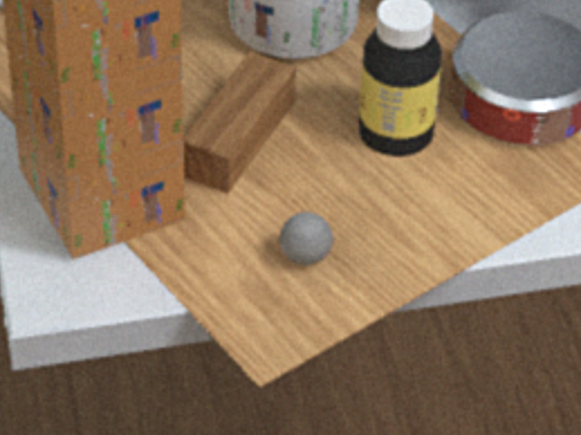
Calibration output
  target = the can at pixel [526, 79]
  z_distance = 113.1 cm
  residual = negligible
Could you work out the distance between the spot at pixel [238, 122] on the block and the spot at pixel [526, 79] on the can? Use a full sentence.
A straight line from the spot at pixel [238, 122] on the block to the spot at pixel [526, 79] on the can would be 16.4 cm long.

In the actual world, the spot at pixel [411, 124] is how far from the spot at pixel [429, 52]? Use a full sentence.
The direct distance between the spot at pixel [411, 124] and the spot at pixel [429, 52] works out to 4.7 cm.

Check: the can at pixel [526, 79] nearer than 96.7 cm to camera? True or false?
false

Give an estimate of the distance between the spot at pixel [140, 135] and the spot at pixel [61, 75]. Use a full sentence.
The vector from the spot at pixel [140, 135] to the spot at pixel [61, 75] has a length of 7.1 cm.

